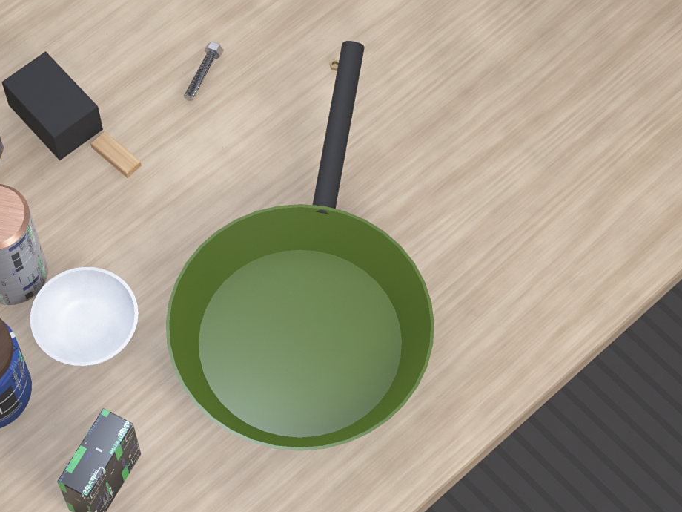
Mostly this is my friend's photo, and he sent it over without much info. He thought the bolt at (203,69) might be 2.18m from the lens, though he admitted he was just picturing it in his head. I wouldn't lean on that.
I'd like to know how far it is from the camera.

1.67m or so.

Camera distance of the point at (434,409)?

About 1.53m.

